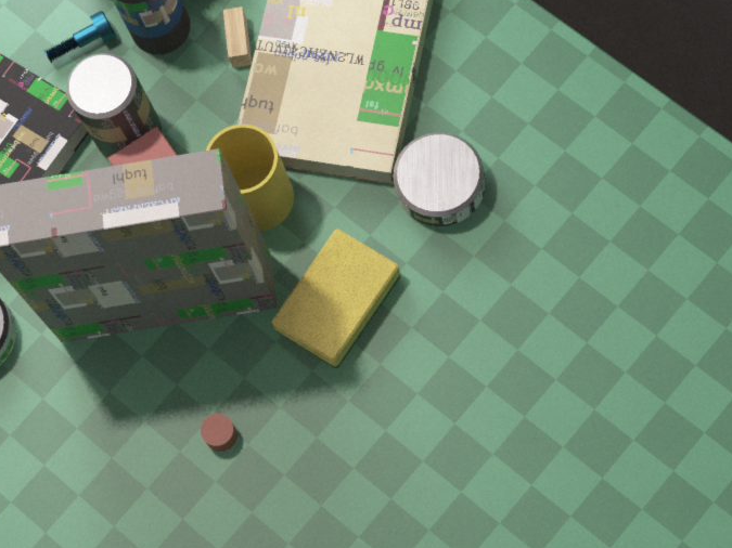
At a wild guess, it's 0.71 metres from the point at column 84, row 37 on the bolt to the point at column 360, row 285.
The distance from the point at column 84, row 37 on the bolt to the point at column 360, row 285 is 0.38 metres.
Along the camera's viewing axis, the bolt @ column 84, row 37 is 2.06 metres out.
